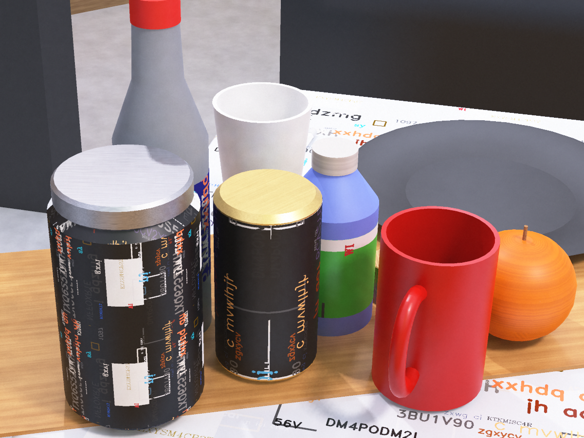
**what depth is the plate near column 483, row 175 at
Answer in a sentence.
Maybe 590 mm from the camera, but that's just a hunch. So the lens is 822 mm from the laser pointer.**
The camera is separated from the plate near column 483, row 175 by 970 mm.

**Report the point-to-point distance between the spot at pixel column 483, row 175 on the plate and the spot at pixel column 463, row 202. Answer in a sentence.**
The straight-line distance between the spot at pixel column 483, row 175 on the plate and the spot at pixel column 463, row 202 is 54 mm.

